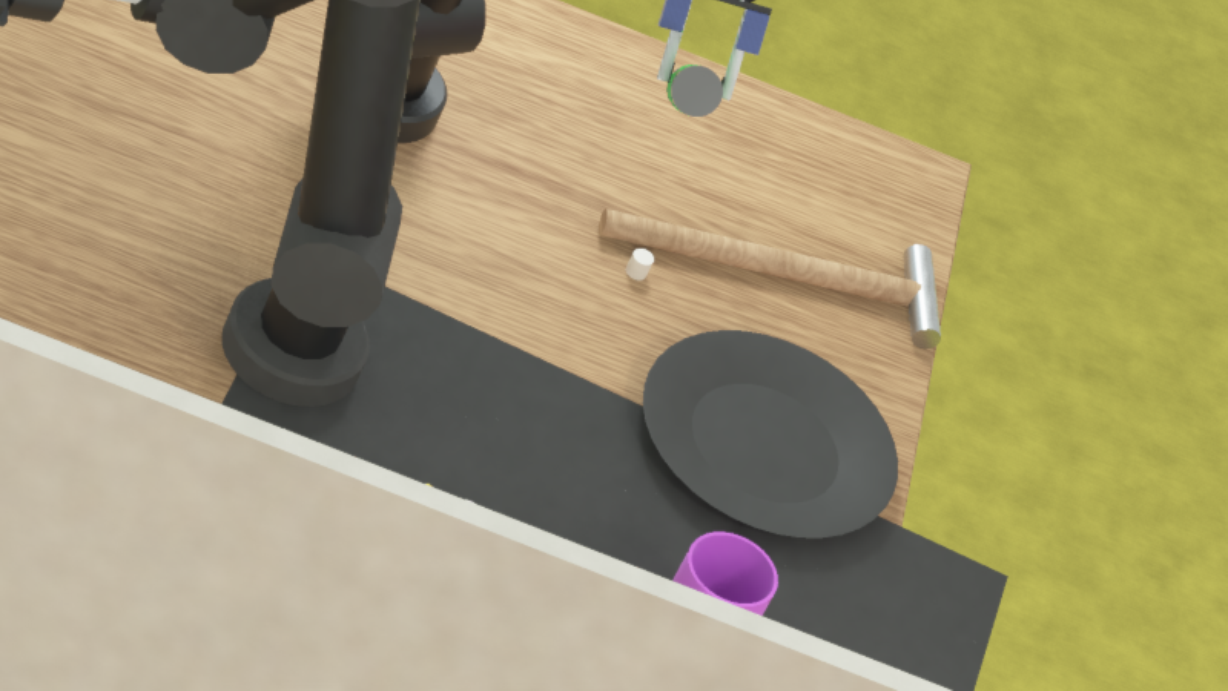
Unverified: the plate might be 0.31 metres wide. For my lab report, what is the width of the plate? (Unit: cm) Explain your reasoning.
Depth ≈ 411.1 cm
Edges: (652, 365), (888, 502)
Size in the image = sqrt((888 - 652)^2 + (502 - 365)^2) = 273 px
Focal length ≈ 4640 px
Real size = depth * size in the image / focal length = 411.1 * 273 / 4640 = 24.2 cm
